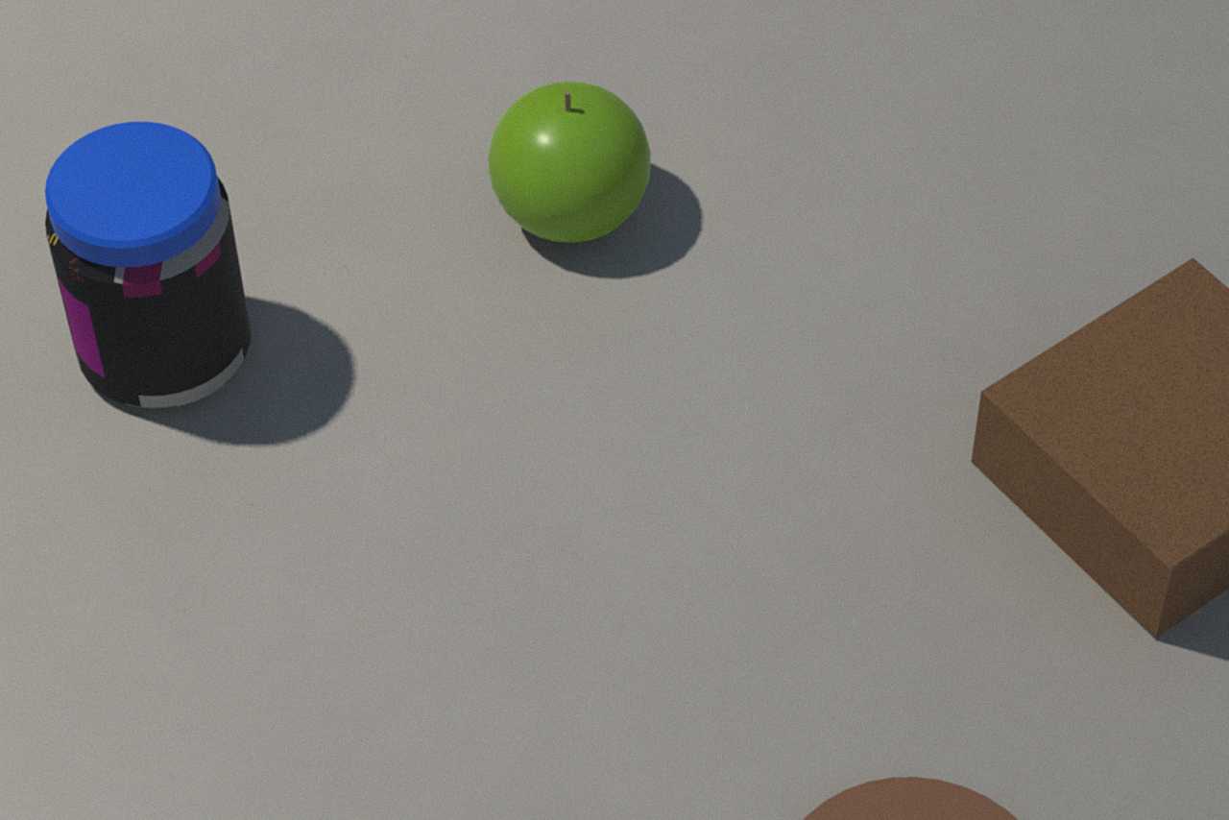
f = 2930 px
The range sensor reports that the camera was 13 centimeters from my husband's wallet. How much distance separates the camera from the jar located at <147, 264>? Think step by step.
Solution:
True span ≈ 11.7 cm
Opposite edges: (121, 123), (170, 406)
Span in pixels = √((170 − 121)² + (406 − 123)²) = 287 px
Distance from the camera = focal length × true span / span in pixels = 2930 × 11.7 / 287 = 119.4 cm
